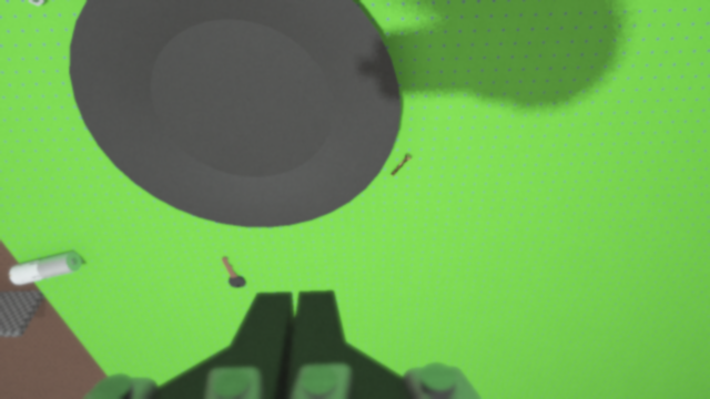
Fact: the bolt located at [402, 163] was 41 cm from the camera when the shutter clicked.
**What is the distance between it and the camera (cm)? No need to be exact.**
41

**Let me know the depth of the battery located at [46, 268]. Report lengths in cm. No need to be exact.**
48

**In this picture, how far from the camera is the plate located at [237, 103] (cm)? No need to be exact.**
37

